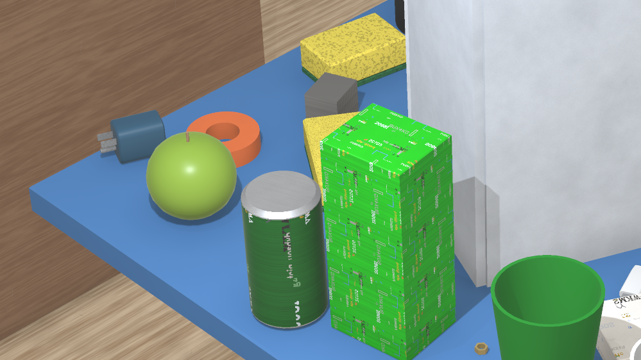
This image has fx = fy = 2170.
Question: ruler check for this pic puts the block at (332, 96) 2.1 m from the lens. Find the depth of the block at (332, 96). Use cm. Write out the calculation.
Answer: Depth ≈ 210.0 cm (from the question)
Answer: 210.0 cm
